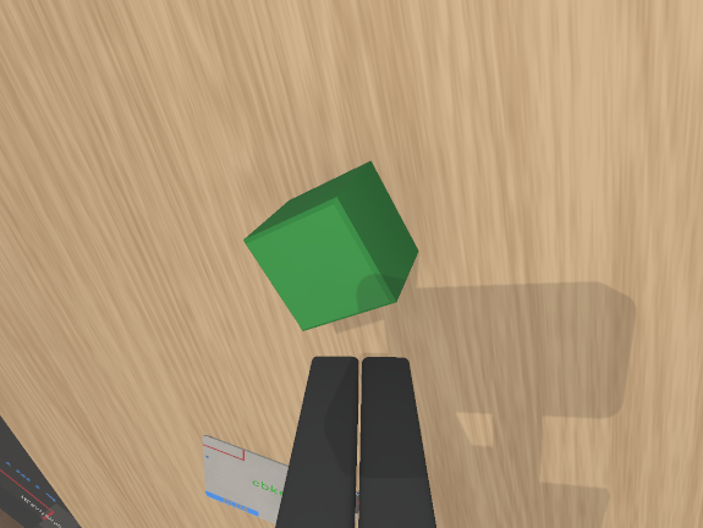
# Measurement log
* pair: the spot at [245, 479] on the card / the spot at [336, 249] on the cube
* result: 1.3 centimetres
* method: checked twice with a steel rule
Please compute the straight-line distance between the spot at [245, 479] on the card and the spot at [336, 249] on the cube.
It looks closer to 18 centimetres, so I'd double-check that 1.3 centimetres.
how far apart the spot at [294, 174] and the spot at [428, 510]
~11 centimetres
